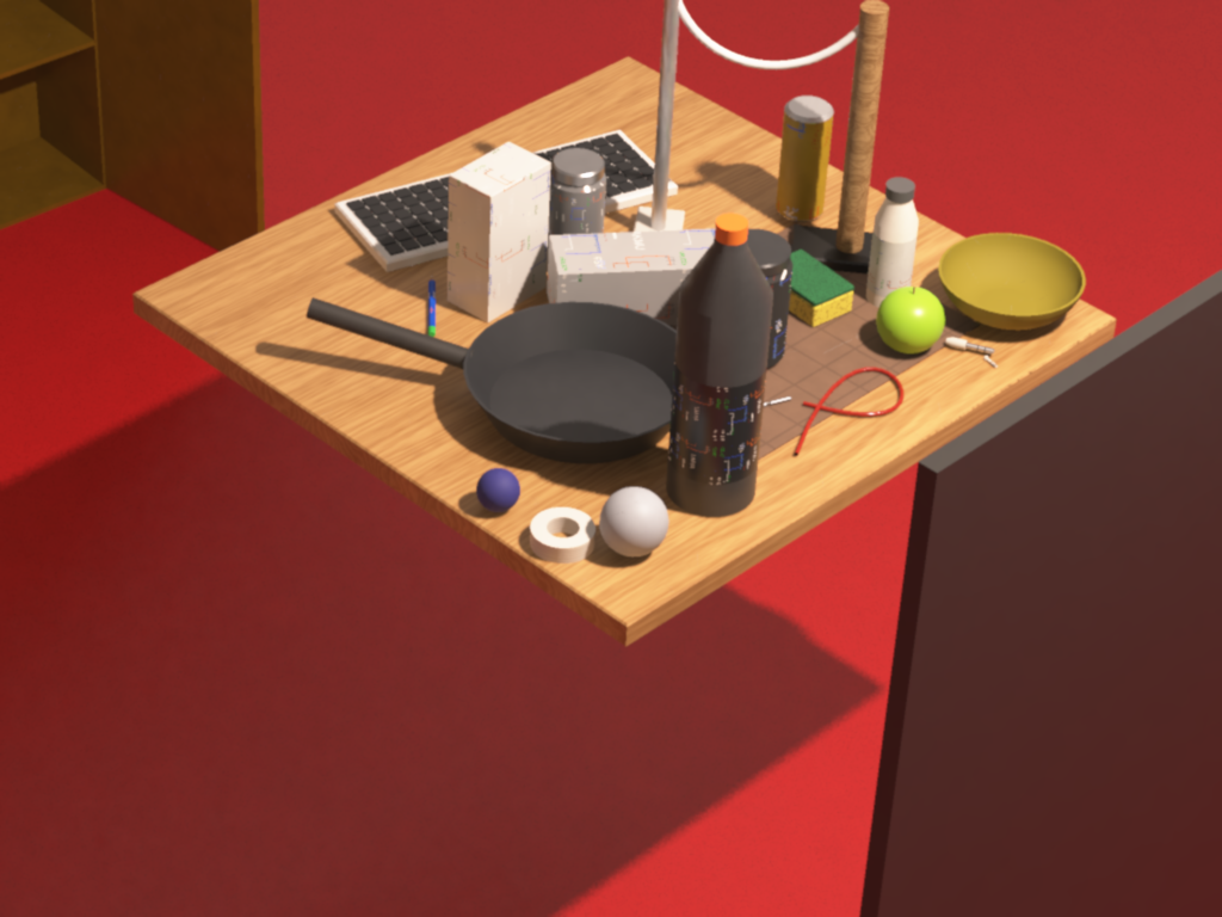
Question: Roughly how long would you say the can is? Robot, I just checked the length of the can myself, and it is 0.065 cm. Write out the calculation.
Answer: 0.065 cm can't be right, so I'll go by the picture.
Depth ≈ 345.3 cm
Endpoints: (797, 221), (810, 97)
Span in the image = sqrt((810 - 797)^2 + (221 - 97)^2) = 125 px
Focal length ≈ 3170 px
Real span = depth * span in the image / focal length = 345.3 * 125 / 3170 = 13.6 cm
